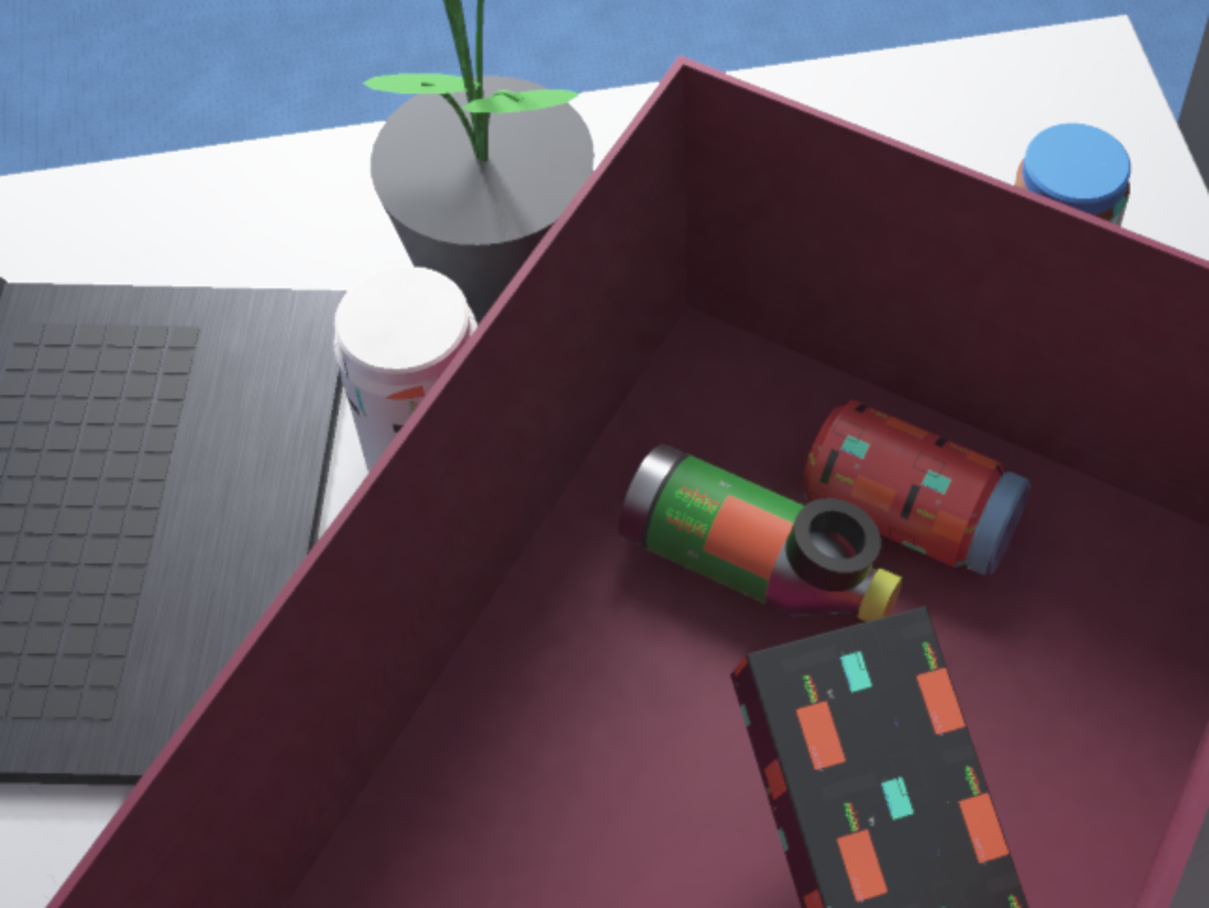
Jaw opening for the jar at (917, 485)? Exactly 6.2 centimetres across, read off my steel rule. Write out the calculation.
Real span = 6.2 cm, as given
So the width is 6.2 cm.
